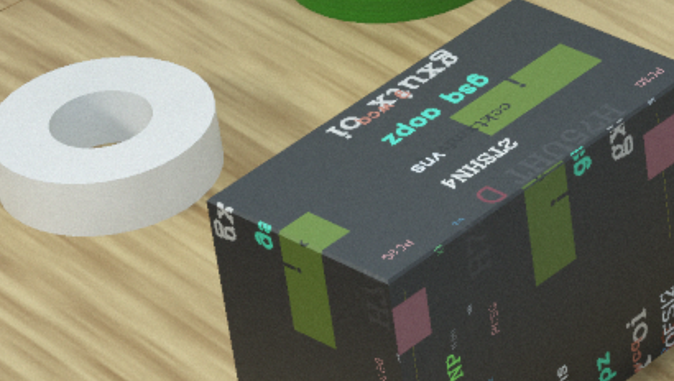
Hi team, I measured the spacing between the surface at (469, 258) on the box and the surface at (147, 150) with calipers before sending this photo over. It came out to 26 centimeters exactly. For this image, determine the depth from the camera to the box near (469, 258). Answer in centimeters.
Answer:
170 centimeters
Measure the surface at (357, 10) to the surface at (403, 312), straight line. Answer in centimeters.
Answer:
37 centimeters
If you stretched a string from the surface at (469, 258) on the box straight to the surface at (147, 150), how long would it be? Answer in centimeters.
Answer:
26 centimeters
